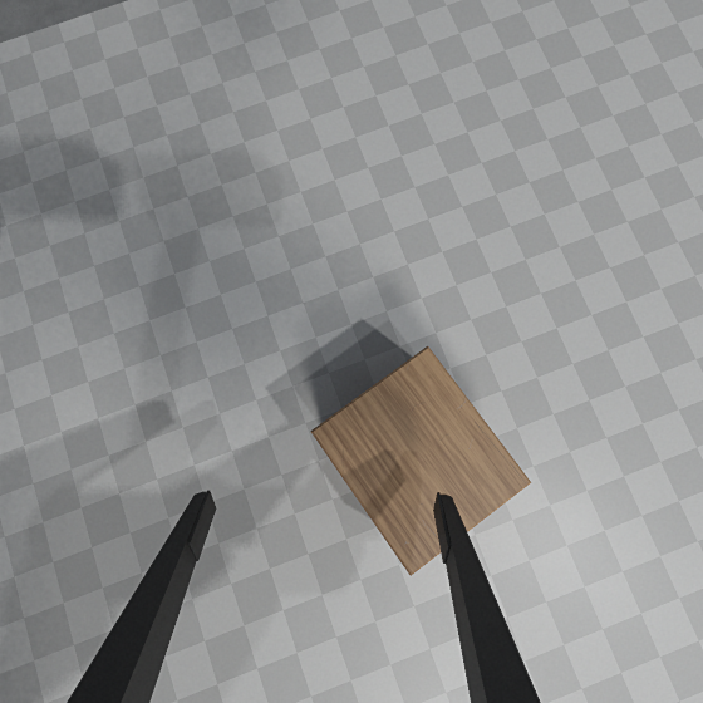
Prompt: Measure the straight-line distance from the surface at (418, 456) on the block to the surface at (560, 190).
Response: 0.159m

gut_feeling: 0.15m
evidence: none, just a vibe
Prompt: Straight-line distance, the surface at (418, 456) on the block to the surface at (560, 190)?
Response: 0.159m

